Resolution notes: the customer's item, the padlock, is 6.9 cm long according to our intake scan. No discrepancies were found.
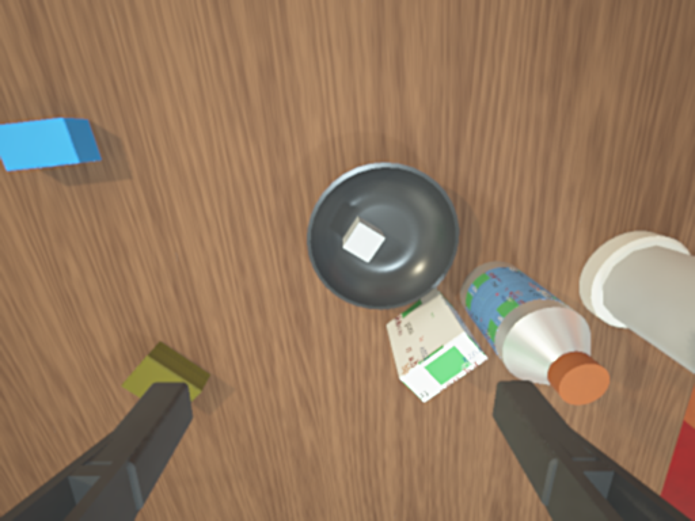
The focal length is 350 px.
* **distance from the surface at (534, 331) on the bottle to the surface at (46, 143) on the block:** 37 cm
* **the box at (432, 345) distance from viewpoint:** 27 cm
